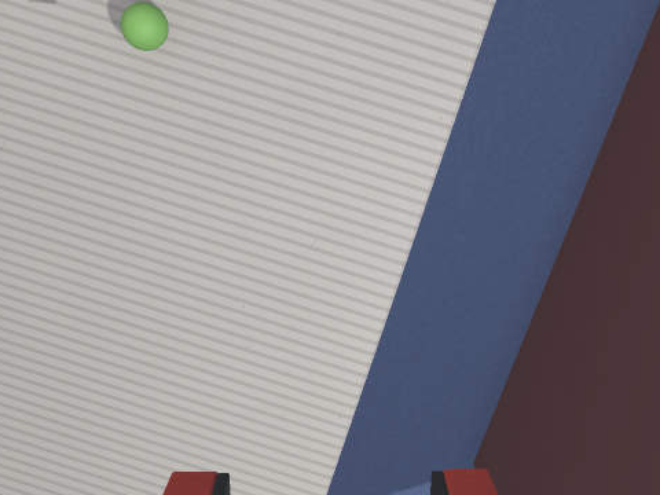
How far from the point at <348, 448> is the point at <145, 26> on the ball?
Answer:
1034 millimetres
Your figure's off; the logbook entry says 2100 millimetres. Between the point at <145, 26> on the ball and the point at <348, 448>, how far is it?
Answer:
2100 millimetres
